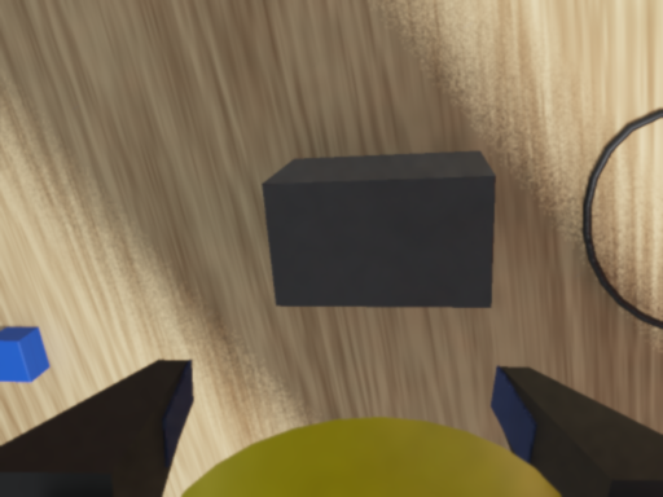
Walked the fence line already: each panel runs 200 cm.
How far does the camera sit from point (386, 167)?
28.2 cm

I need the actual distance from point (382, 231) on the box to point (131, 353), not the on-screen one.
24.5 cm

